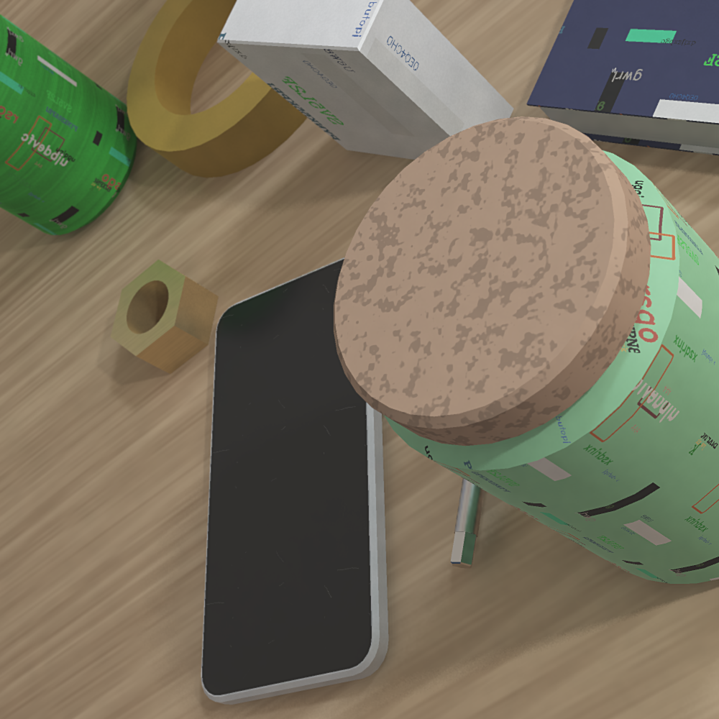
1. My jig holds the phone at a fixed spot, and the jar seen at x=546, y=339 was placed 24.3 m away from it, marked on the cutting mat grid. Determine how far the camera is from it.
About 24.3 cm, going by the photo. Is 24.3 m a typo?
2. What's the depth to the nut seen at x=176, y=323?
49.2 cm or so.
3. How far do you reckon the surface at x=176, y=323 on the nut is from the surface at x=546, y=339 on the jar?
About 27.3 cm.
